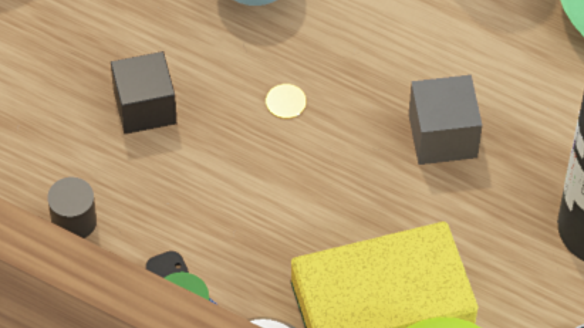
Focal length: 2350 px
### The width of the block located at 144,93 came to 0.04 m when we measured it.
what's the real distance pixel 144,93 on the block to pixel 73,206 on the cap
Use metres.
0.1

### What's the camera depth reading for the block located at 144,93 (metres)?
1.62

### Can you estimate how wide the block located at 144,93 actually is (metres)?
0.04

